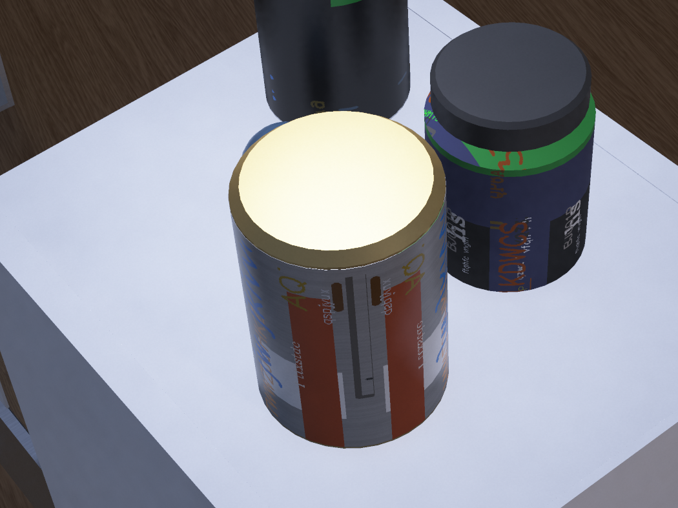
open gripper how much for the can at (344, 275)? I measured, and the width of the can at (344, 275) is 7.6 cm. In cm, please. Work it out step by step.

Actual size ≈ 7.6 cm (from the question)
So the width is 7.6 cm.
